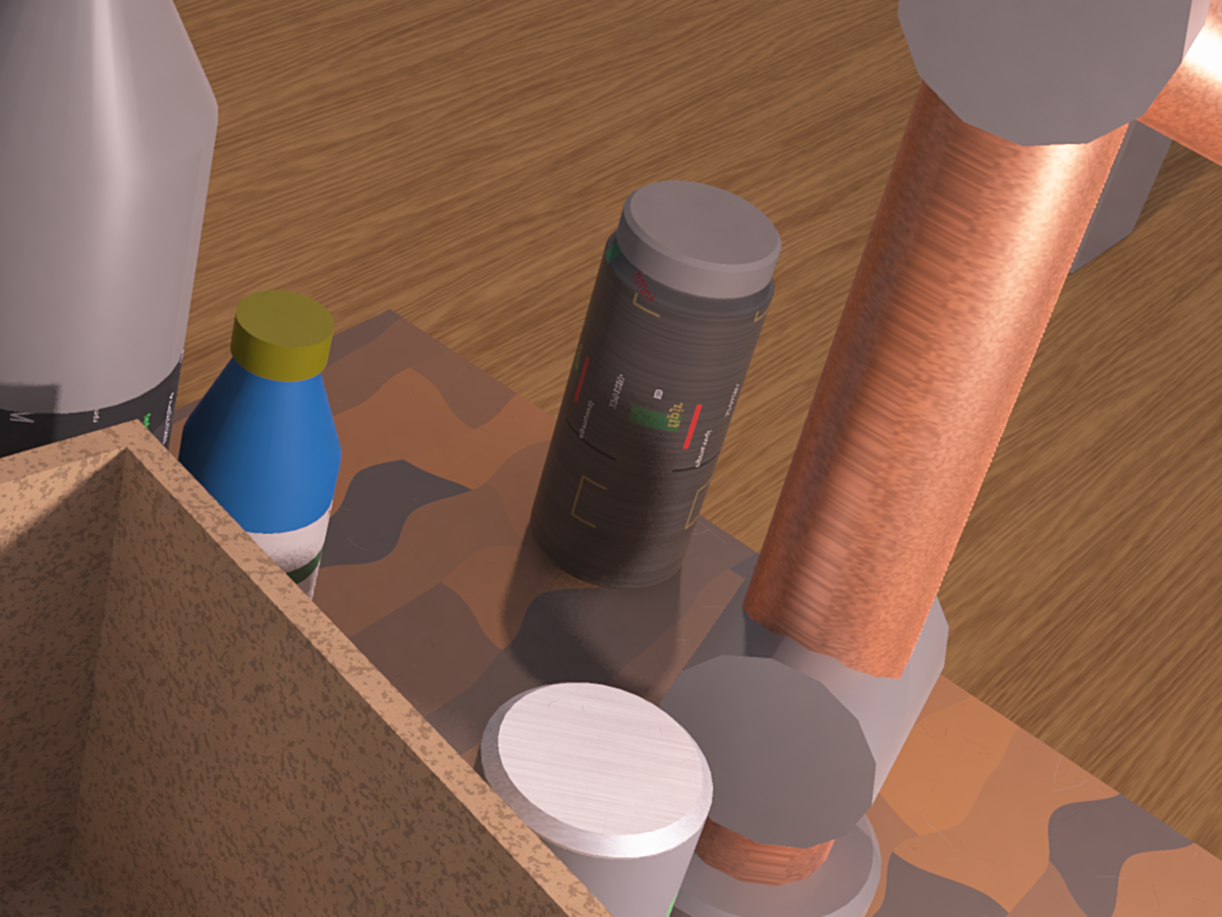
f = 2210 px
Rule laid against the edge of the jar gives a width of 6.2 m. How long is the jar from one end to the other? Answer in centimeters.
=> 16 centimetres
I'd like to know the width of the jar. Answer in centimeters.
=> Roughly 6.2 centimetres. The 6.2 m figure must have the wrong number or unit.
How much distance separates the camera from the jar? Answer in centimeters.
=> 79.8 centimetres
